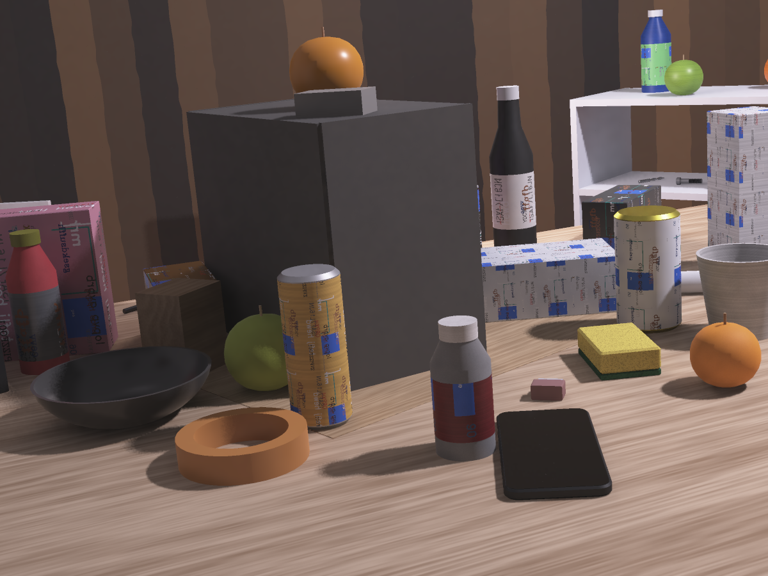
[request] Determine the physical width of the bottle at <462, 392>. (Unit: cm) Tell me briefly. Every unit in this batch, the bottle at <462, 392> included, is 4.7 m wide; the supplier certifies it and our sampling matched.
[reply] About 4.7cm, going by the photo. Is 4.7 m a typo?
